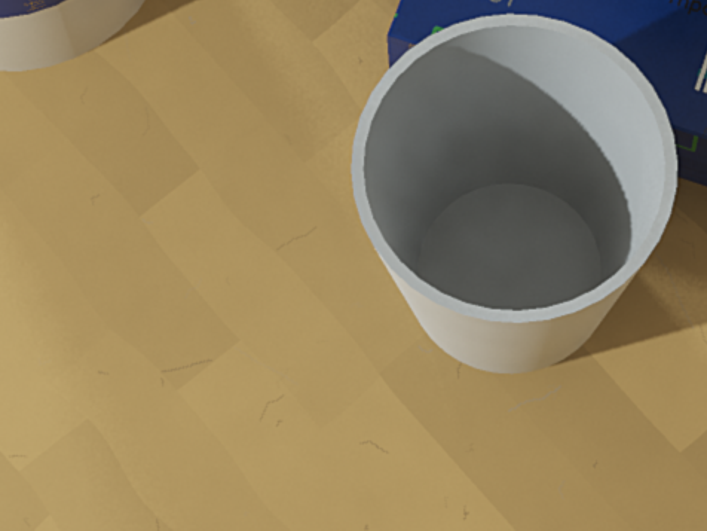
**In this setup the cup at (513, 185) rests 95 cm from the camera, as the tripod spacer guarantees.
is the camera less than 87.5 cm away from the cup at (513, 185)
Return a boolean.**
false

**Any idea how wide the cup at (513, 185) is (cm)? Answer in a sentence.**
The true width of the cup at (513, 185) is 9.1 cm.

